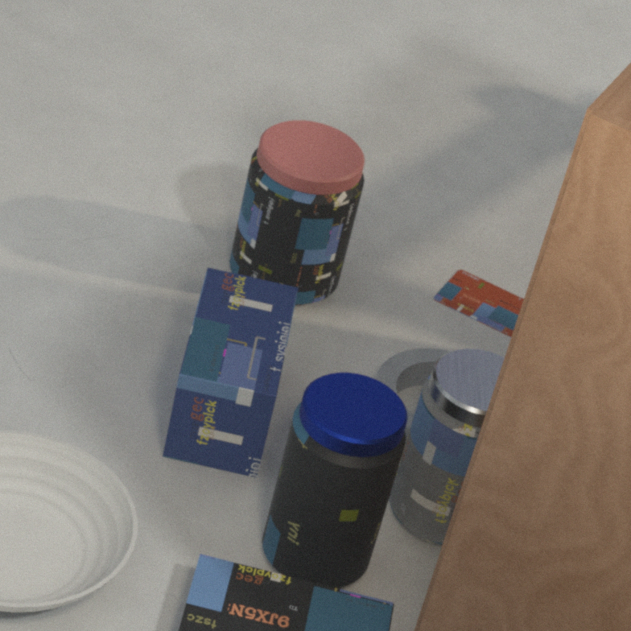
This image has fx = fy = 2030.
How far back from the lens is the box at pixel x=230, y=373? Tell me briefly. About 55 in from the camera.
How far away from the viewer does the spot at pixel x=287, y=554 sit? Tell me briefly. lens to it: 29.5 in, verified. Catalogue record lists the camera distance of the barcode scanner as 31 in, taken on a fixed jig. 29.5 in.
